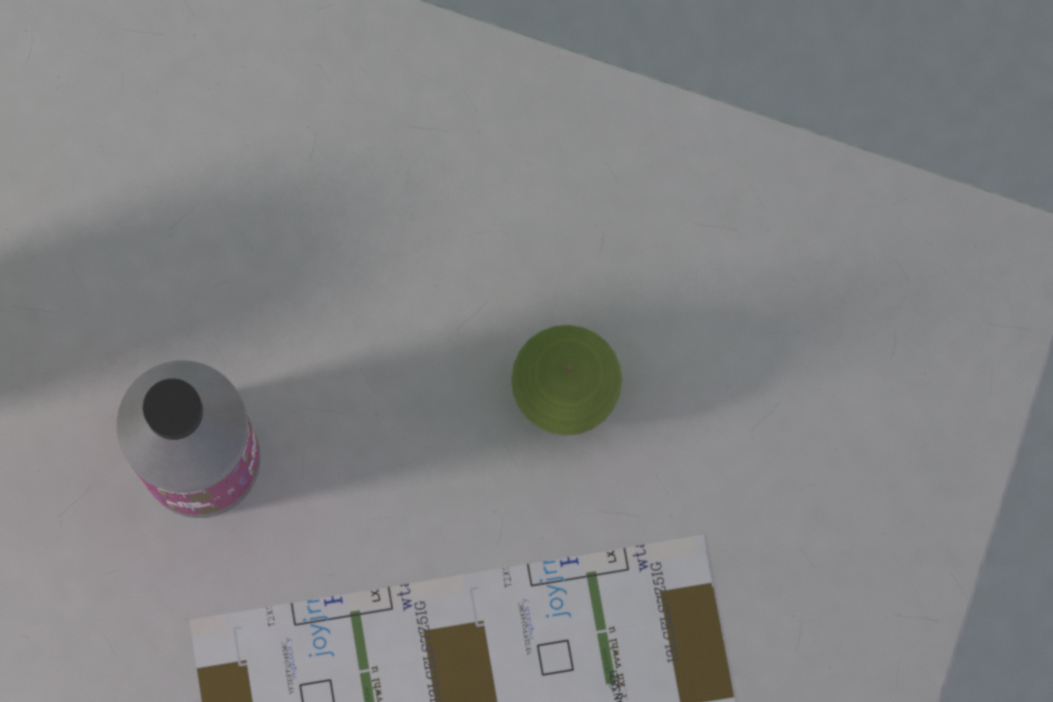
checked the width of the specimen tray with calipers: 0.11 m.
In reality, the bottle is 0.07 m wide.
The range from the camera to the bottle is 1.35 m.
